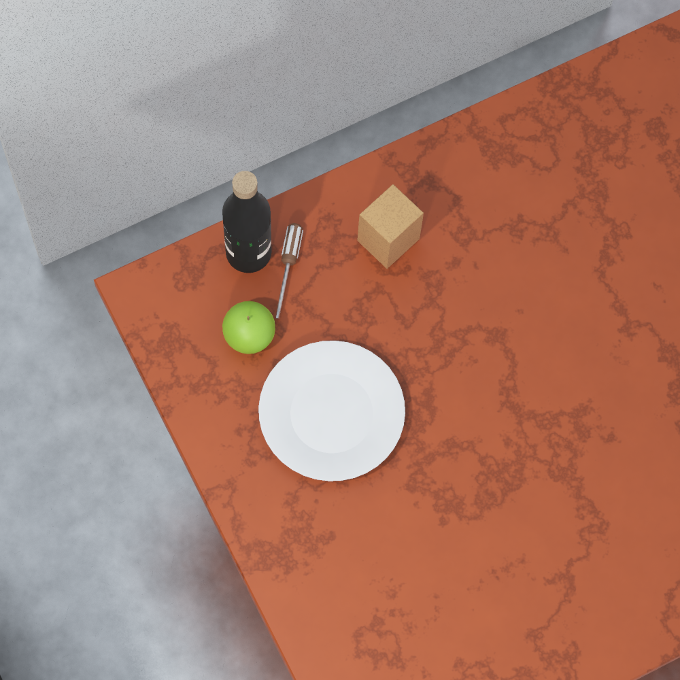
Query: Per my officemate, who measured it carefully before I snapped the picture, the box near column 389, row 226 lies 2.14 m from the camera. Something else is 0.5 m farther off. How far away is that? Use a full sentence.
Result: That would be 2.64 m.
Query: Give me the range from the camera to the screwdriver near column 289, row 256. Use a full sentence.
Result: The distance from the camera to the screwdriver near column 289, row 256 is 2.19 m.
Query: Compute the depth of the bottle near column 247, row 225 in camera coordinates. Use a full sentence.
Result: The distance from the camera to the bottle near column 247, row 225 is 2.08 m.
